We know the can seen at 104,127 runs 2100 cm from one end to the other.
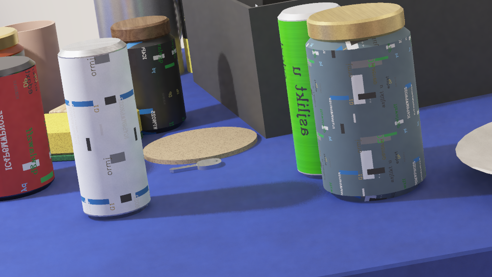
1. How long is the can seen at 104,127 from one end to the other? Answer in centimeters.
Roughly 13.9 cm. The 2100 cm figure must have the wrong number or unit.
